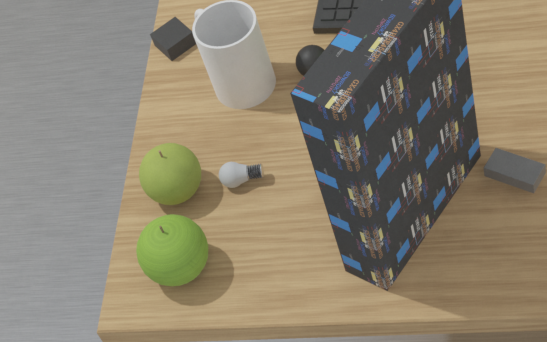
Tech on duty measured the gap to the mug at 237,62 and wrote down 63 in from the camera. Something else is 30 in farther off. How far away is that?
93 in
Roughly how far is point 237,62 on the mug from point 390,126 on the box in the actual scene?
~14.7 in
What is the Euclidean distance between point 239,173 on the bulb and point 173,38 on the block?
~11.3 in
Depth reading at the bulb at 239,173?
~61.9 in
